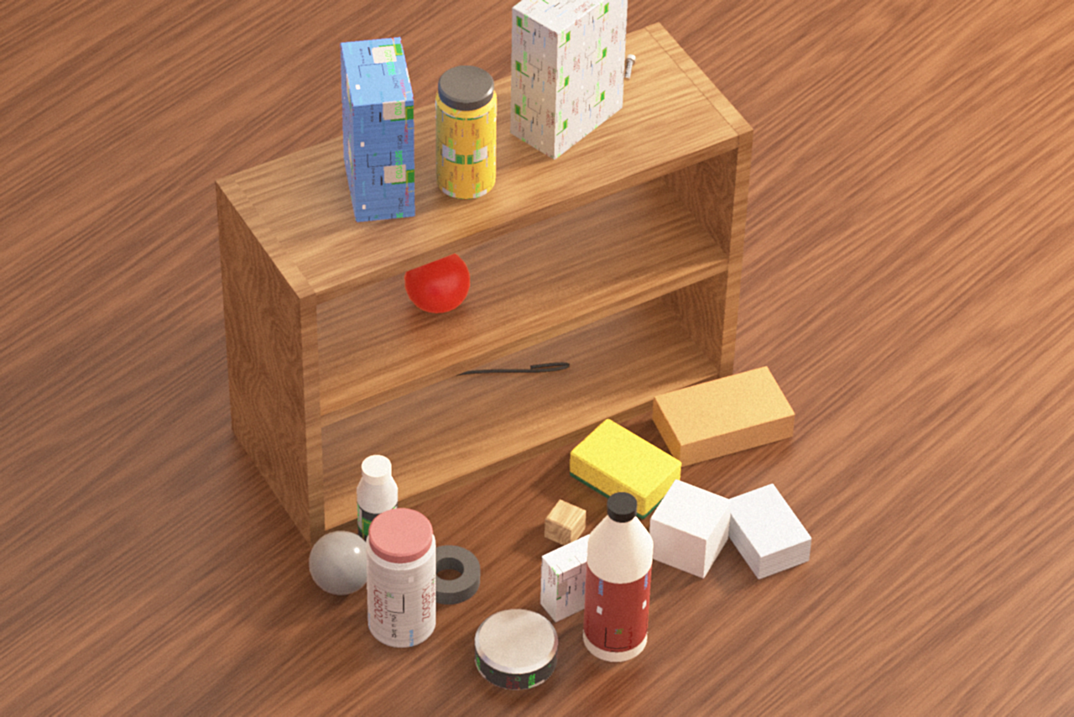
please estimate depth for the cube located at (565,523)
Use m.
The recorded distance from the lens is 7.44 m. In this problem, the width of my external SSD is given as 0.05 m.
7.44 m.
